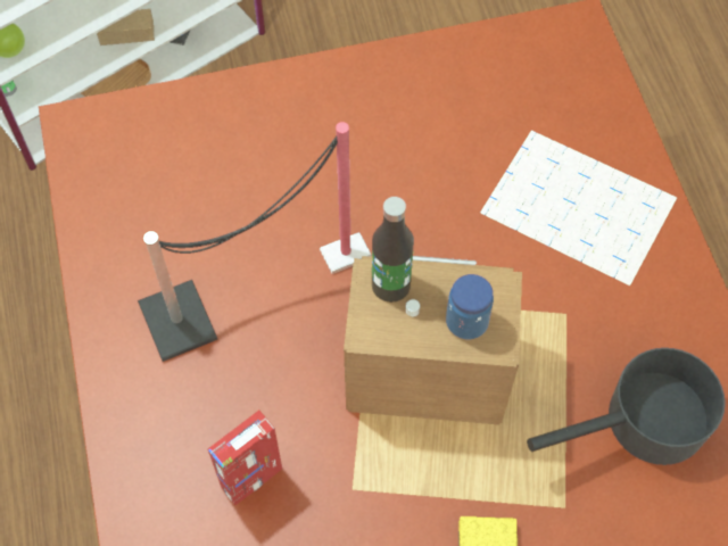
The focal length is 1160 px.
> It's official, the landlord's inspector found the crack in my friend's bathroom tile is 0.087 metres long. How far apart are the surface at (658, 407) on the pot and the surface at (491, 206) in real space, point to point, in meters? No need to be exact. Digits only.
0.5
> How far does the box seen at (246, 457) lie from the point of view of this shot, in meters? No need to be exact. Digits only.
1.7
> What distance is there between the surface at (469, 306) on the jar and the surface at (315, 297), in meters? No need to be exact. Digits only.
0.5
